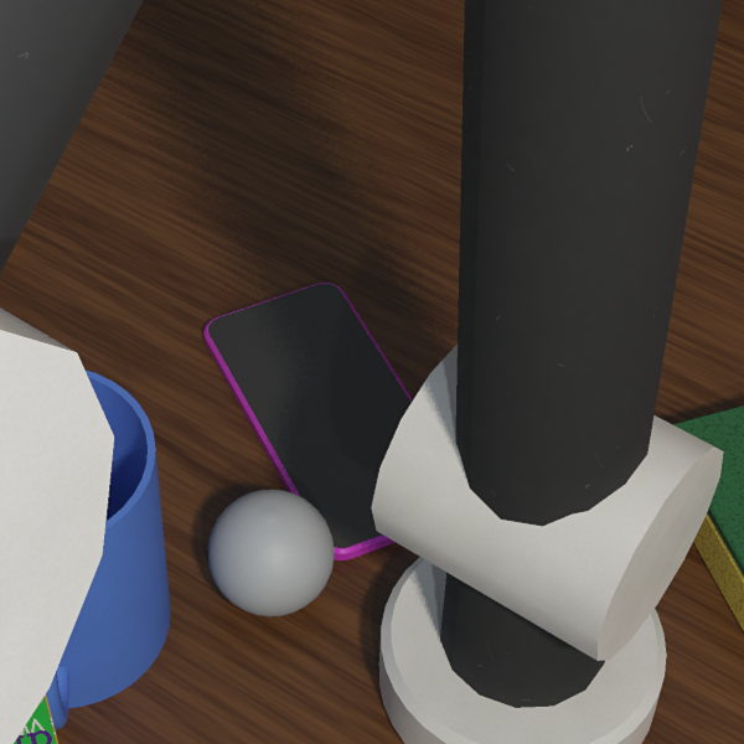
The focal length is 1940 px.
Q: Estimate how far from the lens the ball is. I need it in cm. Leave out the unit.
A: 79.7
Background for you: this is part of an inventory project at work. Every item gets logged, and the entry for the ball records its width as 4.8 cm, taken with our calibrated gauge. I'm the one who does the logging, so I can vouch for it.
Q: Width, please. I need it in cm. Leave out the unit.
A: 4.8
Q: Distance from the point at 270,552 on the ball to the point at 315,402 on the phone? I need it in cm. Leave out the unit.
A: 11.3
